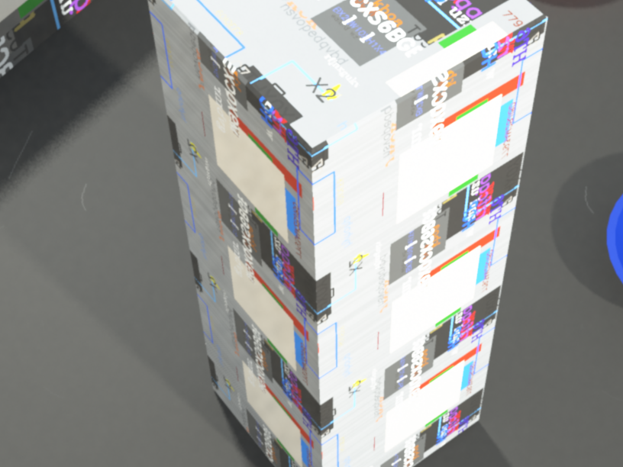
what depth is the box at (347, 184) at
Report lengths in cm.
Looks like 29.2 cm.
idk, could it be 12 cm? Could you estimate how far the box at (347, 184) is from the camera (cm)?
Depth: 29.2 cm.
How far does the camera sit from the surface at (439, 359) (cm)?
The surface at (439, 359) sits about 39.5 cm away.
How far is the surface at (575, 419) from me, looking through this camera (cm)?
I'd estimate 45.5 cm.
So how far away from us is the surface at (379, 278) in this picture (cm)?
33.4 cm.
